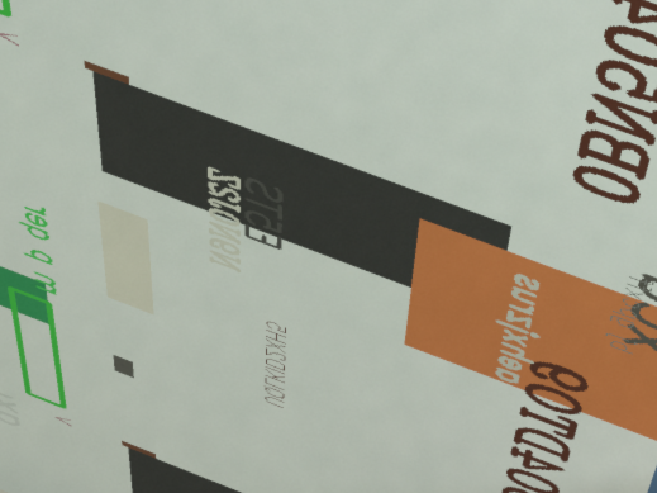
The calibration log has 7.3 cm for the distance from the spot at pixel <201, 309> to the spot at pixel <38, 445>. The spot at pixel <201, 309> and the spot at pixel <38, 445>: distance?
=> 7.3 cm.
